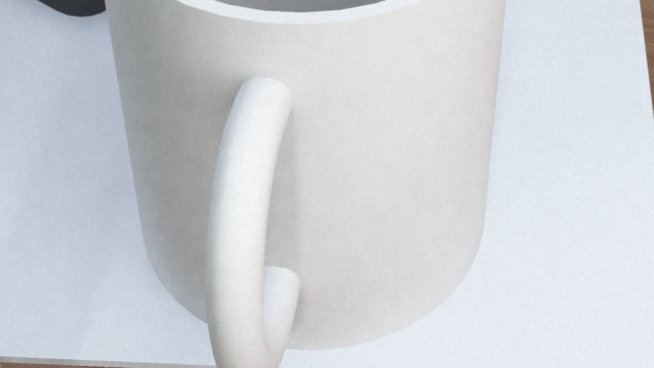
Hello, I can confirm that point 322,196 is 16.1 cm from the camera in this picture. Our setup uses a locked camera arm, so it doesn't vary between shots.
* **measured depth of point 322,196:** 16.1 cm.
